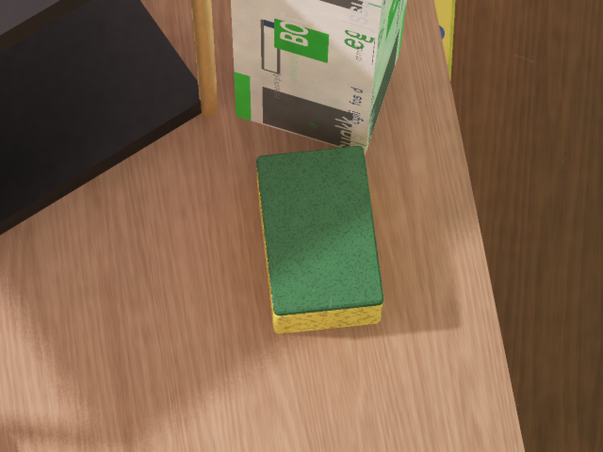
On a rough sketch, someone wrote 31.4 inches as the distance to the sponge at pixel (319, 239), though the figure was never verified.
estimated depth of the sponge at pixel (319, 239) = 43.2 inches
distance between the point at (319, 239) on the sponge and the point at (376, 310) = 1.8 inches
